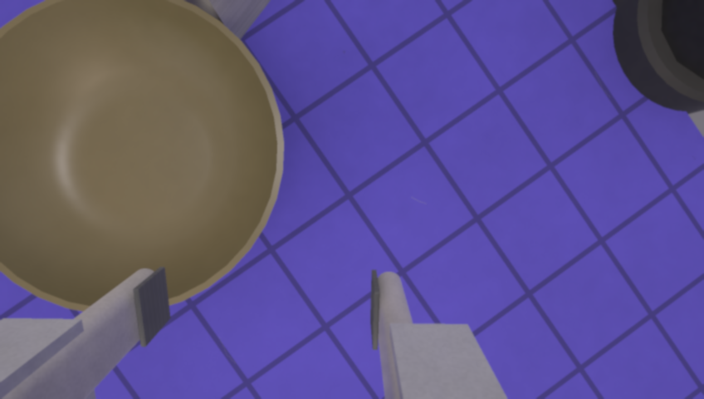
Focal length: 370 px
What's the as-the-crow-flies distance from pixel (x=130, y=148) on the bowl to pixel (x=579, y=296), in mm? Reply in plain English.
That's roughly 259 millimetres.
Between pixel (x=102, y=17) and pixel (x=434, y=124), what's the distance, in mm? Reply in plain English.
174 millimetres or so.
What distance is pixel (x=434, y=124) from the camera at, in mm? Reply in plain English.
The depth is 206 millimetres.
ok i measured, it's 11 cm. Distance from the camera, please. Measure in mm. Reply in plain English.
You said it's 110 millimetres.
